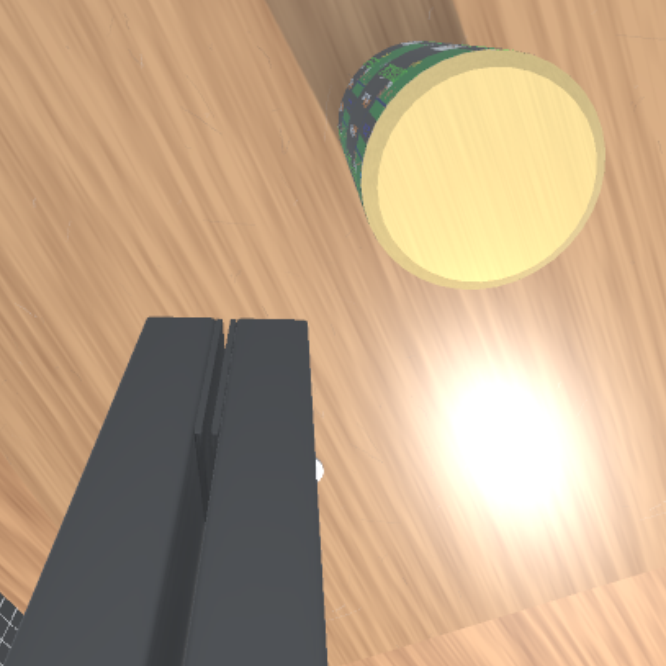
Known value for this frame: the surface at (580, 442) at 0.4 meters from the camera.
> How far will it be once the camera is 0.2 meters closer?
0.2 meters
